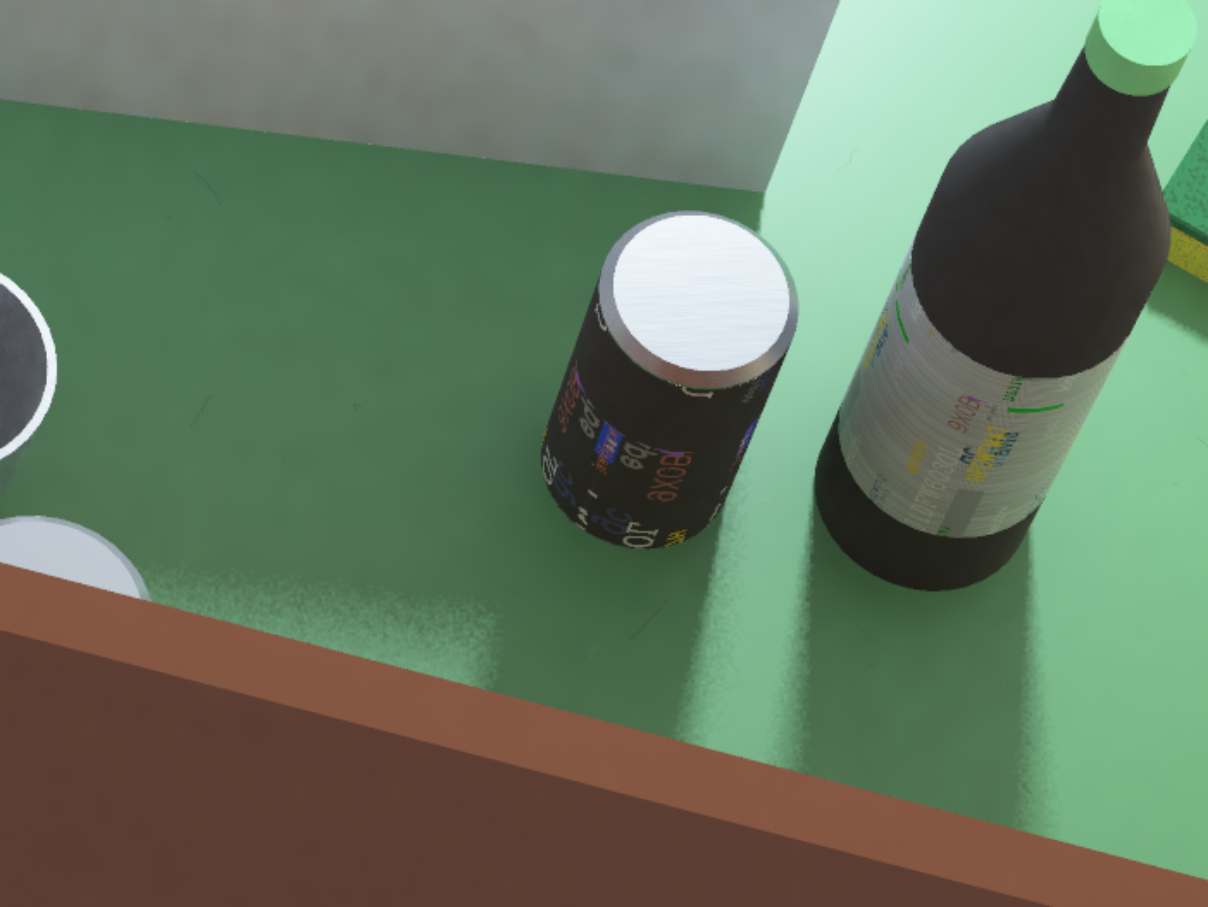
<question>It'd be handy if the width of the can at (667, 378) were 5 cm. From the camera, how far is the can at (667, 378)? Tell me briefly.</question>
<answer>Around 189 cm.</answer>
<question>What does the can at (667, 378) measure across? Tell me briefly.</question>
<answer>Approximately 6 cm.</answer>
